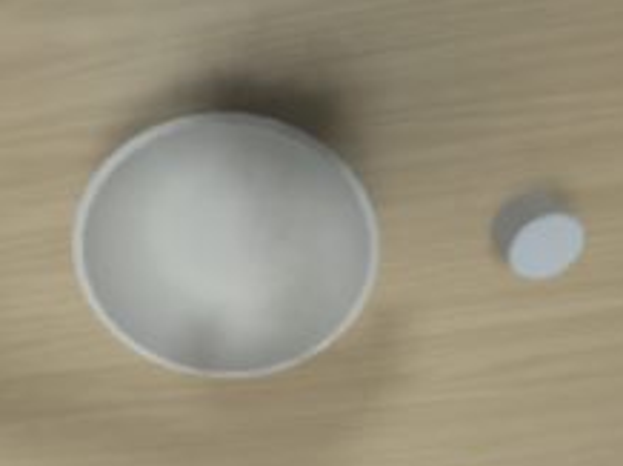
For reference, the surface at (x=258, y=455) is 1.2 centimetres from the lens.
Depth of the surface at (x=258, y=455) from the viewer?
That 1.2 centimetres doesn't fit this picture. I'd estimate 27.1 centimetres.
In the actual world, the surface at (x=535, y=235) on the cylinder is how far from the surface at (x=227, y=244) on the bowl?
11.3 centimetres
